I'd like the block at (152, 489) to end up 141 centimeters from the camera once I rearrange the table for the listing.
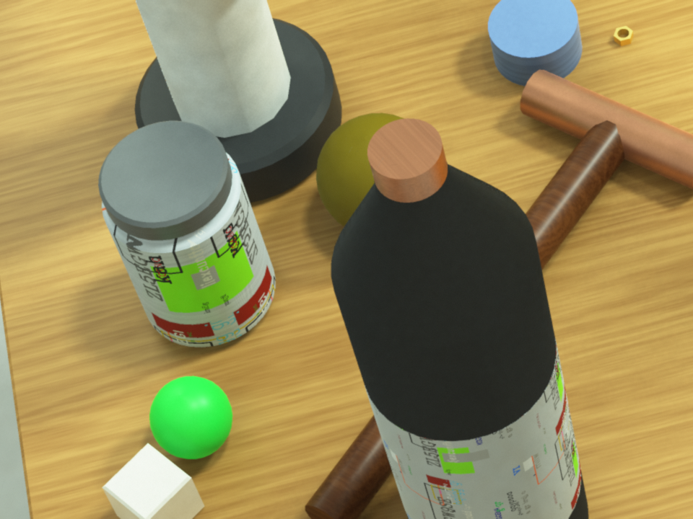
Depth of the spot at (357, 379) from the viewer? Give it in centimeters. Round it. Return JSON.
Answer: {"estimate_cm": 128}
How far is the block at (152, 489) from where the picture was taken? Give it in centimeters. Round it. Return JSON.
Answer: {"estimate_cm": 122}
